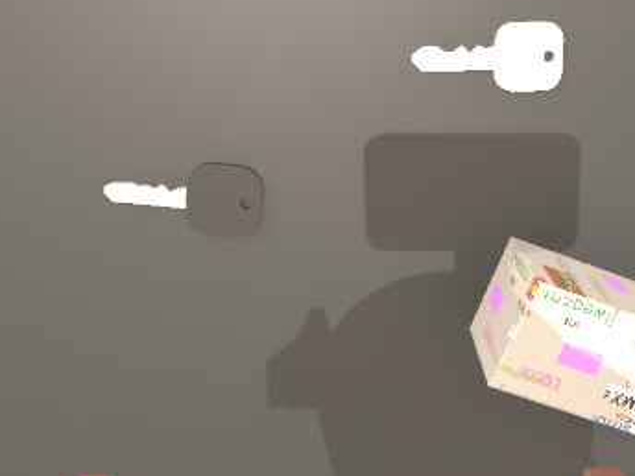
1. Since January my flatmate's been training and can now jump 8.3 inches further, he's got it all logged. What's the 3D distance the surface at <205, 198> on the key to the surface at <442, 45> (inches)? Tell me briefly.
Just about 3.9 inches.
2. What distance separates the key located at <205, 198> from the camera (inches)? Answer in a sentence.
It's about 10.8 inches away.
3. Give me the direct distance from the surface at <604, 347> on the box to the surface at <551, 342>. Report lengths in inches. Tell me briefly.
Roughly 0.7 inches in a straight line.
